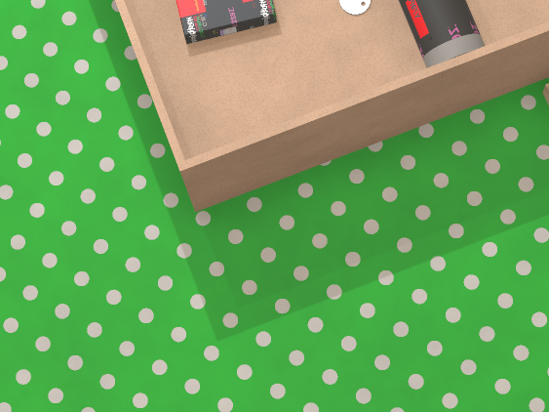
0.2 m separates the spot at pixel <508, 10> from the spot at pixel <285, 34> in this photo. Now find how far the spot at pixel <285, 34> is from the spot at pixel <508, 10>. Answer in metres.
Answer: The stated value is 0.2 m.
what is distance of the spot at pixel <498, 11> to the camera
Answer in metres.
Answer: 1.84 m.
